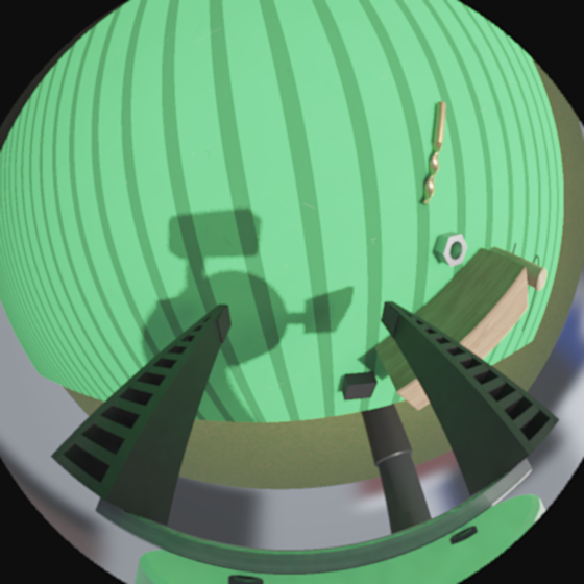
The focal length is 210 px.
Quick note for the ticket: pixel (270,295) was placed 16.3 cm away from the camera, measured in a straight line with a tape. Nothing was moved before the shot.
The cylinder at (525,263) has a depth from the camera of 9.9 cm.
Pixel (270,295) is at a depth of 16.3 cm.
